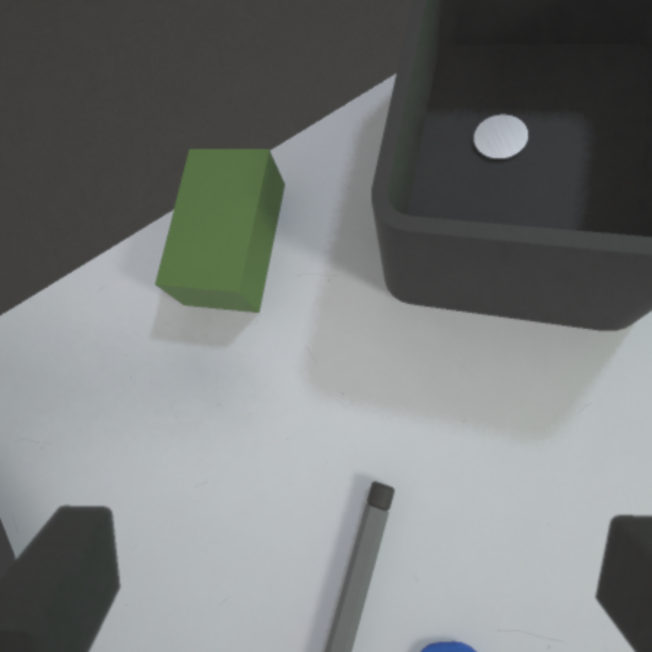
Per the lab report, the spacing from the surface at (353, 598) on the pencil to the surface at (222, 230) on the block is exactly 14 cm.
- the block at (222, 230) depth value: 18.8 cm
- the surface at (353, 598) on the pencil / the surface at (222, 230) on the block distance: 14 cm
